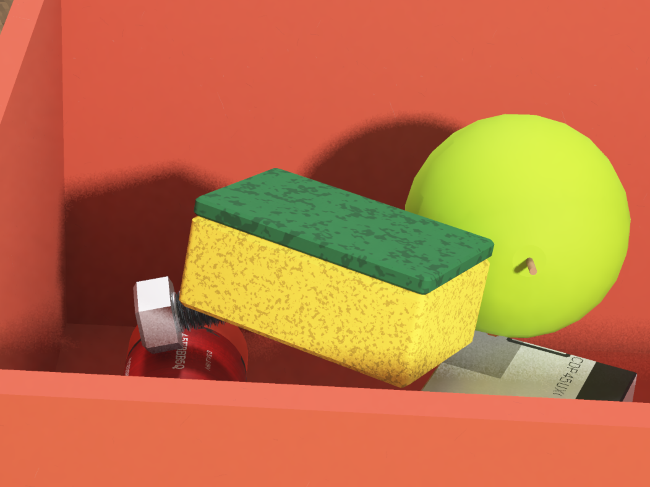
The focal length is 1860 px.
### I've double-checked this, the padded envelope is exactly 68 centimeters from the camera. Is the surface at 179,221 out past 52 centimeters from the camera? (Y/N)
Y

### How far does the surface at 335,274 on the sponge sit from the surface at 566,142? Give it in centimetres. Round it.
10 centimeters

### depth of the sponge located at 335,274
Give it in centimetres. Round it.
59 centimeters

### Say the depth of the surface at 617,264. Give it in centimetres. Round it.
64 centimeters

